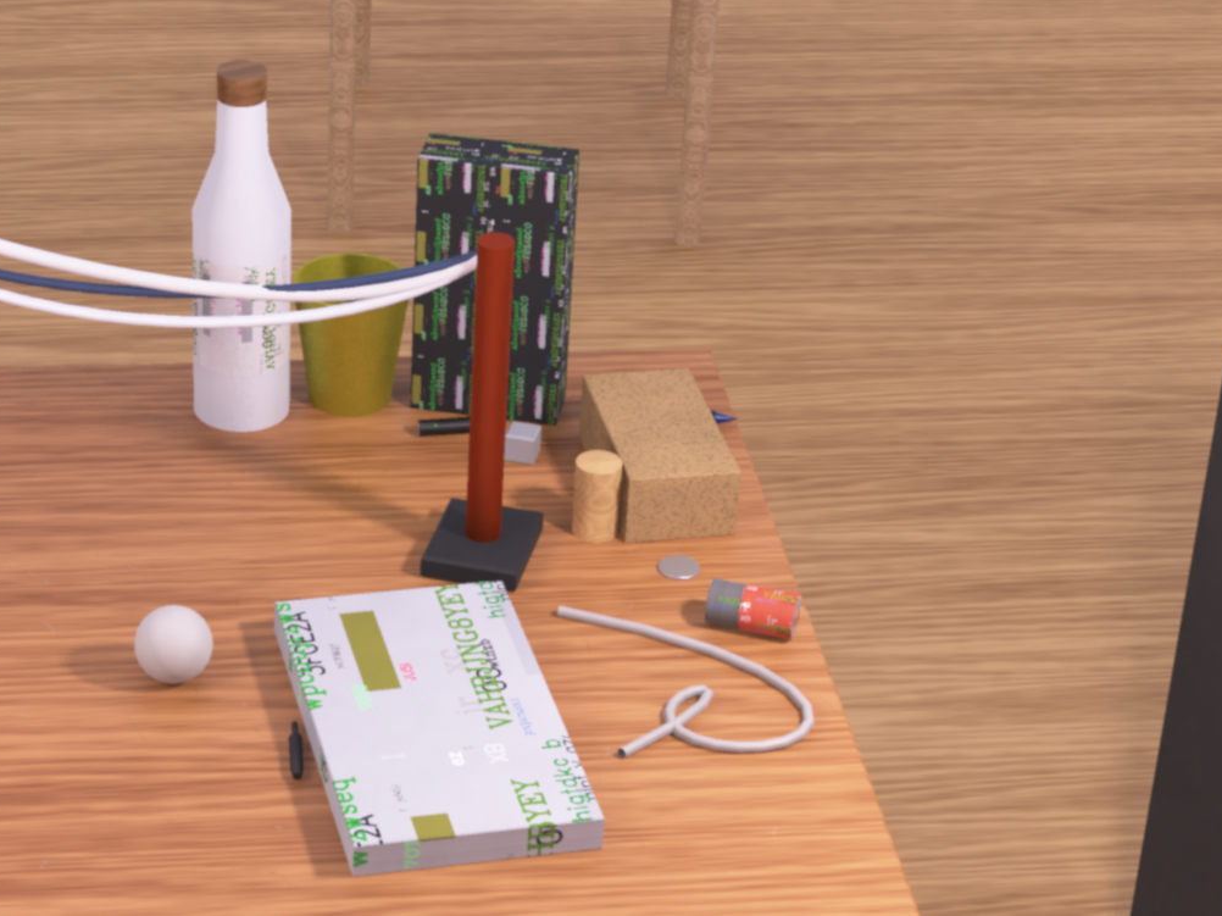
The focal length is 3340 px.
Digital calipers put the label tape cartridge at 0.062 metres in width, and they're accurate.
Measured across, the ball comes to 0.04 metres.
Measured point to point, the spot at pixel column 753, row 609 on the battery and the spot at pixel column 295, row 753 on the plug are 0.28 metres apart.
